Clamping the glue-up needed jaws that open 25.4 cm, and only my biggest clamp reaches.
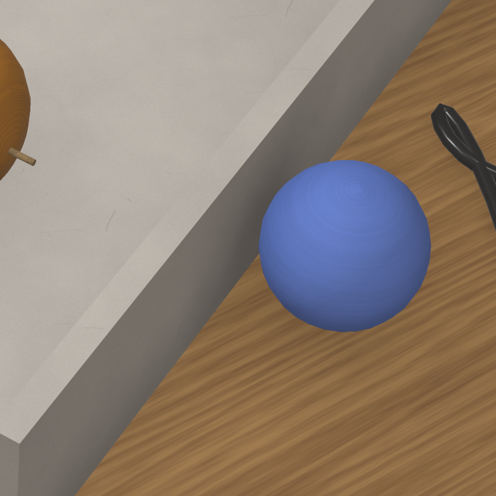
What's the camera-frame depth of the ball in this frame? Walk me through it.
True size ≈ 6.0 cm
Opposite edges: (258, 246), (430, 246)
Size in pixels = 430 - 258 = 172 px
Focal length ≈ 2140 px
Distance = focal length × true size / size in pixels = 2140 × 6.0 / 172 = 74.7 cm
